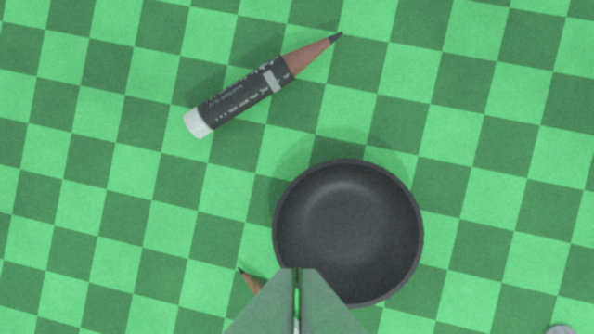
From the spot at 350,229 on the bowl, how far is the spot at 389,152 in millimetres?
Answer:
Just about 57 mm.
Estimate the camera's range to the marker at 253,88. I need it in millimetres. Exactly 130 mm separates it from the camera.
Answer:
No need to estimate: it's 130 mm.
